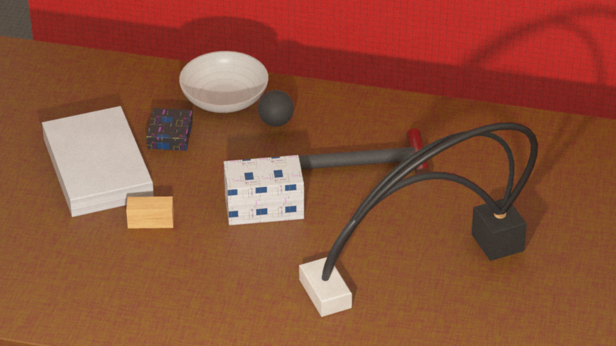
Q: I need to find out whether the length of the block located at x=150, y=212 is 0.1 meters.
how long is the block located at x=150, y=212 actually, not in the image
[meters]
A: 0.08 meters
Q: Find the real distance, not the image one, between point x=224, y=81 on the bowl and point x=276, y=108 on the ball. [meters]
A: 0.18 meters
